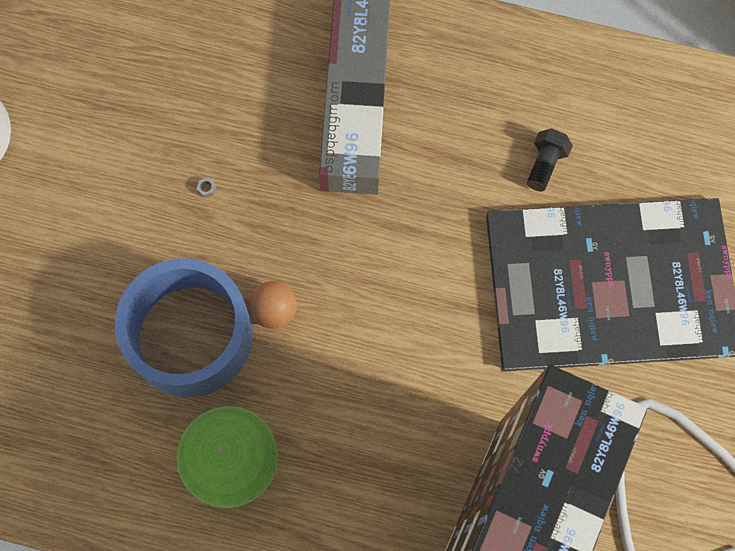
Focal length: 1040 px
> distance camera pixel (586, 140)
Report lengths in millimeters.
about 829 mm
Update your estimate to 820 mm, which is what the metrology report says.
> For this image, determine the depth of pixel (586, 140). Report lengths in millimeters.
820 mm
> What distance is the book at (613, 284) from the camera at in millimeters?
about 774 mm
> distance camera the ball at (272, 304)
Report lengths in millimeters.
about 743 mm
